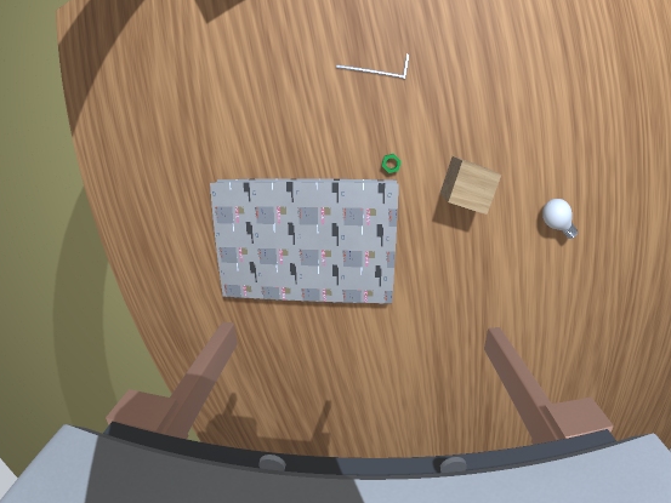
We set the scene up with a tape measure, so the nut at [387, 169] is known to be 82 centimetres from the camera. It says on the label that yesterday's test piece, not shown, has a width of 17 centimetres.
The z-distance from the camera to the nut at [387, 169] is 82 centimetres.
